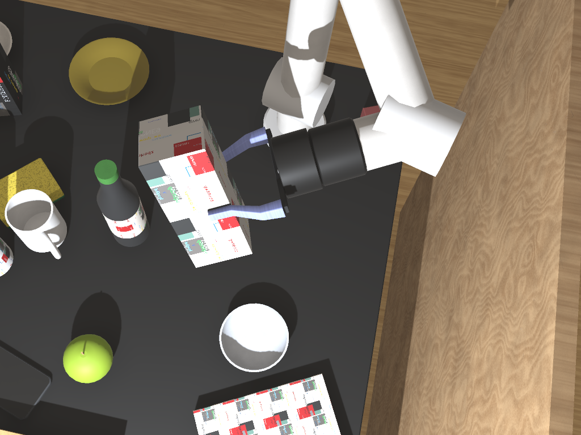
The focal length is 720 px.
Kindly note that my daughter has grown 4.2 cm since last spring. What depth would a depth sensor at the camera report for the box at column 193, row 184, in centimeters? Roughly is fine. 82 cm
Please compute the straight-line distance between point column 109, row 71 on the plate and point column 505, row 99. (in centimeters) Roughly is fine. 70 cm
